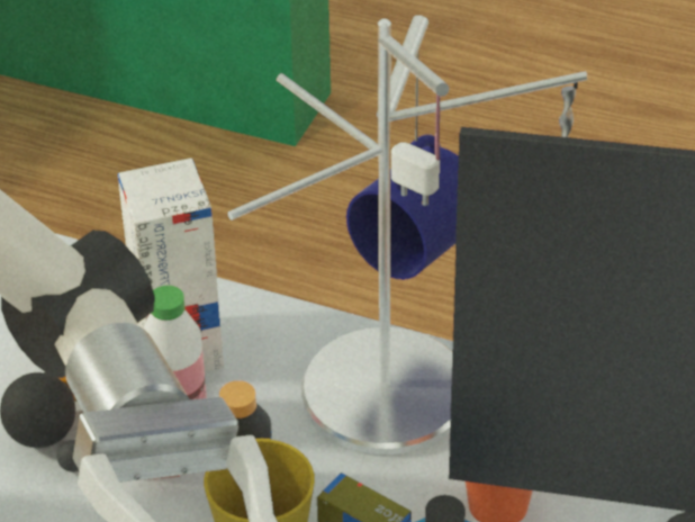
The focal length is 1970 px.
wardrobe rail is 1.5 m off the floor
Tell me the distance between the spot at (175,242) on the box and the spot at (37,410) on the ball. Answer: 0.19 m.
